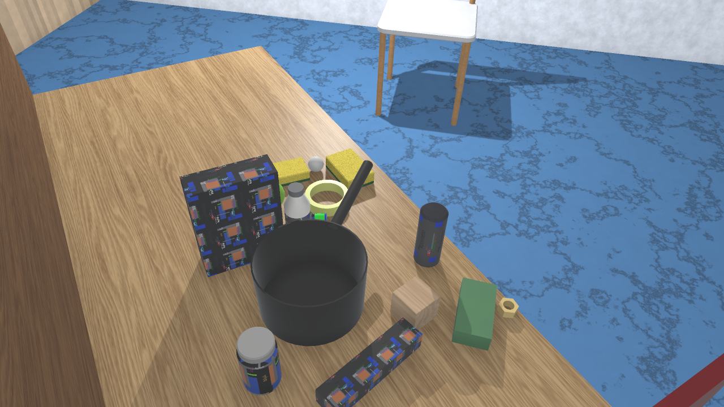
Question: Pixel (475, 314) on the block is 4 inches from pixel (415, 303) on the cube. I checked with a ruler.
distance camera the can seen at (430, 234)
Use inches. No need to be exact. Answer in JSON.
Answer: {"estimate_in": 35}

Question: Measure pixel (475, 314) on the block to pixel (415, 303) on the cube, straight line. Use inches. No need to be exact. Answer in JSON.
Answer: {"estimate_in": 4}

